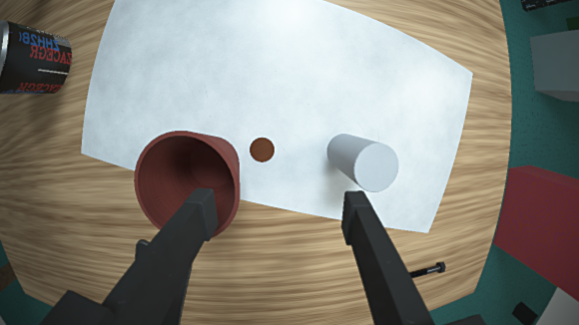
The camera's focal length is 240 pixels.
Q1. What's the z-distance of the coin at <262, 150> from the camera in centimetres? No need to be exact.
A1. approximately 22 centimeters

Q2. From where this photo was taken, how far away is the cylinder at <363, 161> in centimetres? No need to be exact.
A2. approximately 15 centimeters

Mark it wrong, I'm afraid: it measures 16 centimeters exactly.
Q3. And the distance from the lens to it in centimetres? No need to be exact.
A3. 16 centimeters

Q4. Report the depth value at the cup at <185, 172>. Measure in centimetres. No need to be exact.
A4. approximately 22 centimeters

